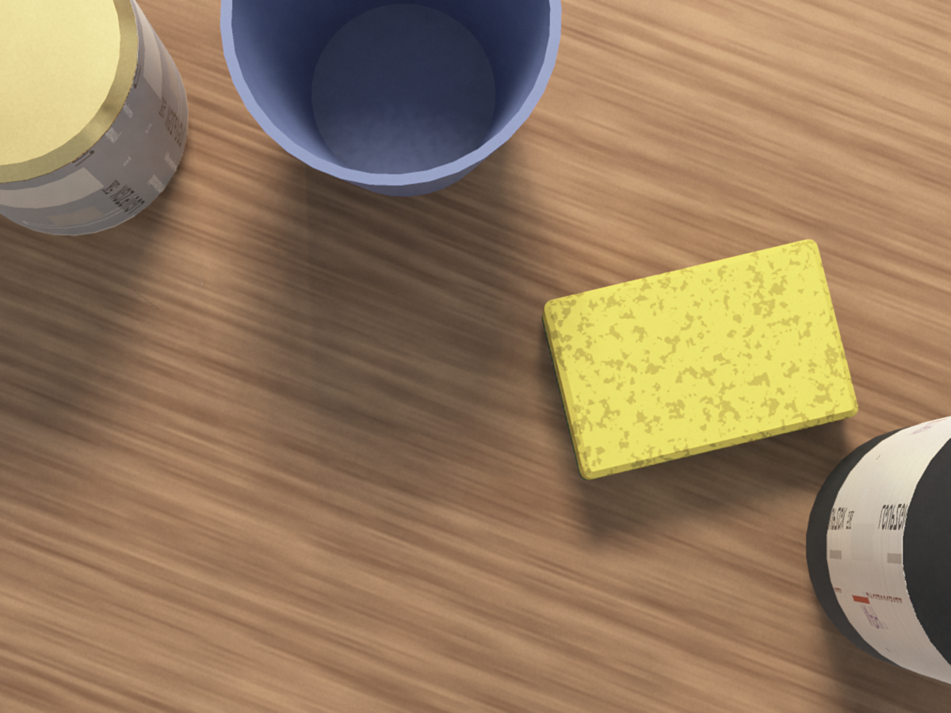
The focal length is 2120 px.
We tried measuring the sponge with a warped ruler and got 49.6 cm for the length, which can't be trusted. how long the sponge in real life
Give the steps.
Depth ≈ 63.9 cm
Endpoints: (560, 392), (837, 326)
Apparent size = √((837 − 560)² + (392 − 326)²) = 285 px
Real size = depth × apparent size ÷ focal length = 63.9 × 285 ÷ 2120 = 8.6 cm
